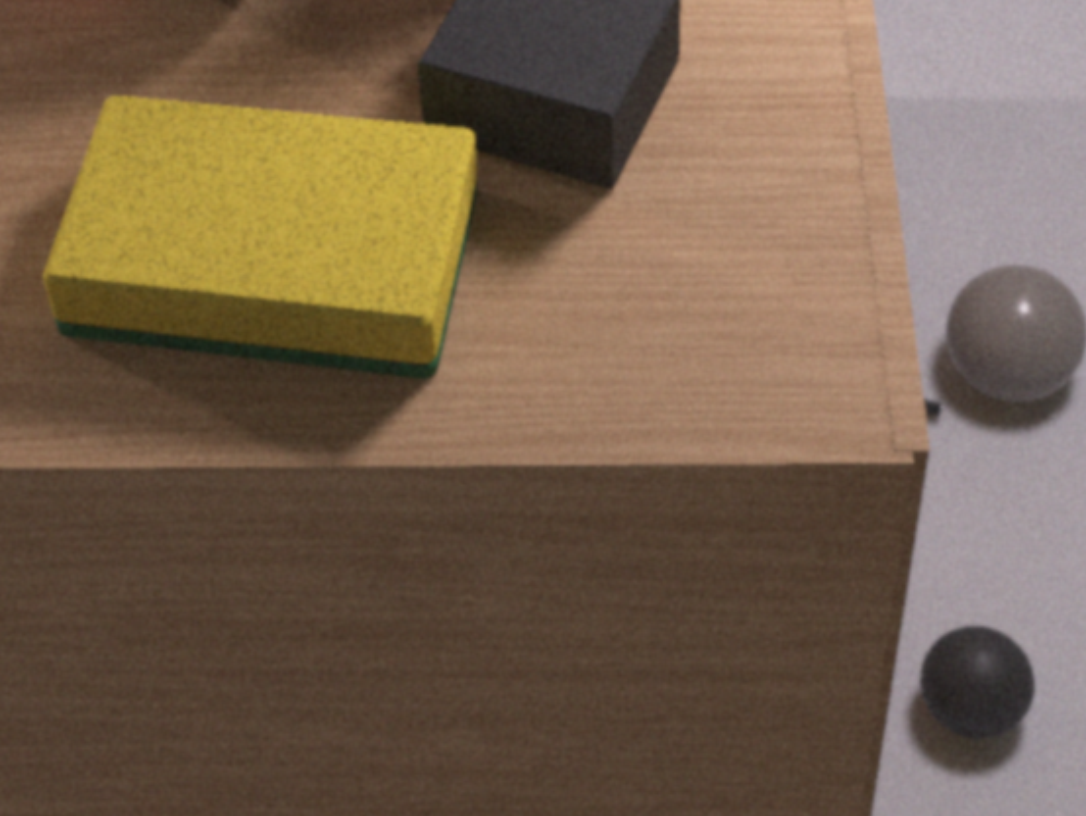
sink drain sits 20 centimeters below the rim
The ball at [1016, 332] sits 119.5 centimeters from the camera.
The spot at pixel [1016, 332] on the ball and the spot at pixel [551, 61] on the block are 59 centimeters apart.
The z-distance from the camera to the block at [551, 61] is 68.6 centimeters.
